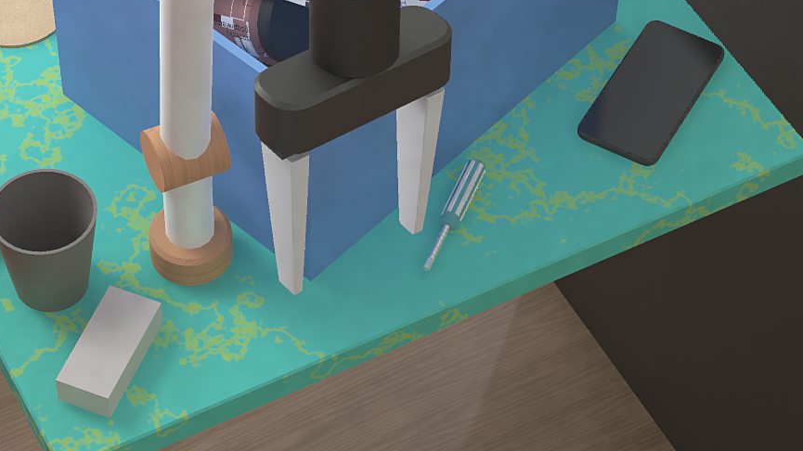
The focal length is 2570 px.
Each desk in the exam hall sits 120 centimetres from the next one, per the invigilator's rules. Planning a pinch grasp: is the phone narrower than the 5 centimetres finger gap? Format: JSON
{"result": false}
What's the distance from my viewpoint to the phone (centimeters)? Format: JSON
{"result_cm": 224}
